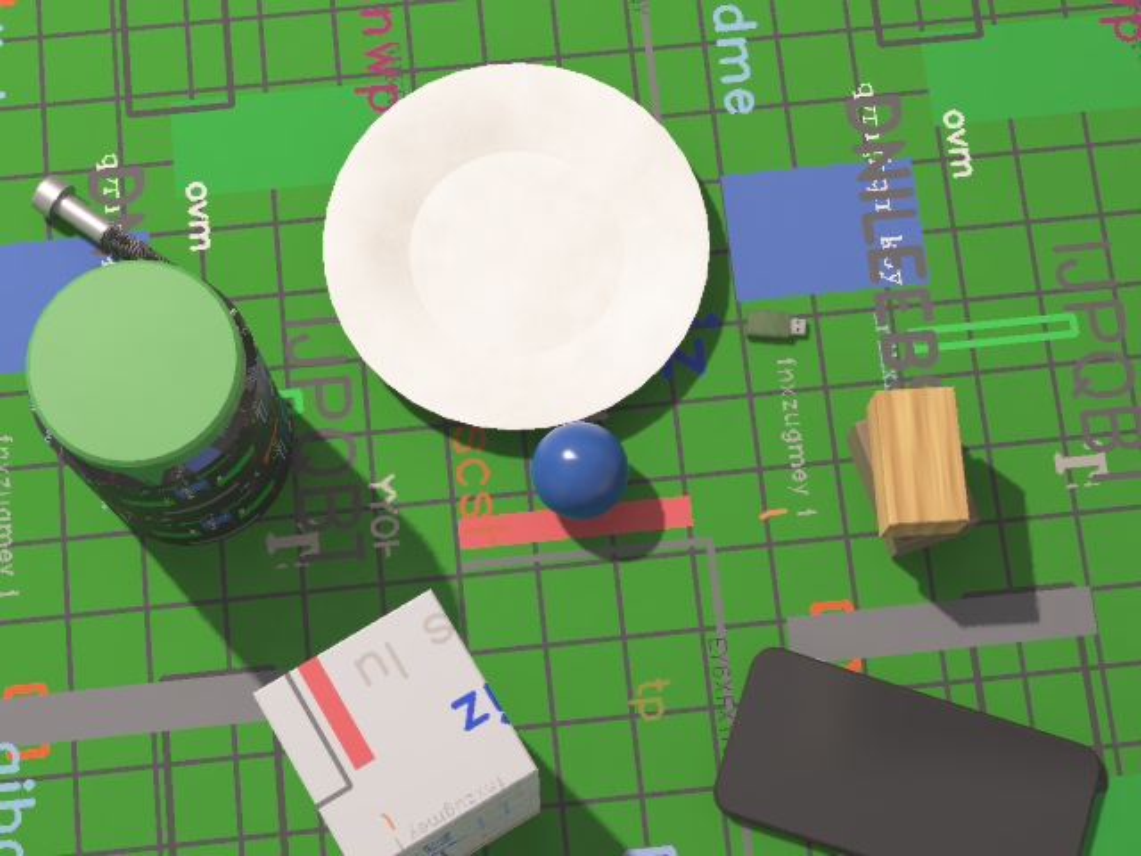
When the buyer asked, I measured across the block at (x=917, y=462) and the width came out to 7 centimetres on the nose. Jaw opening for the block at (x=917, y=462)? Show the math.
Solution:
Physical span = 7.0 cm (your figure)
Answer: 7.0 cm
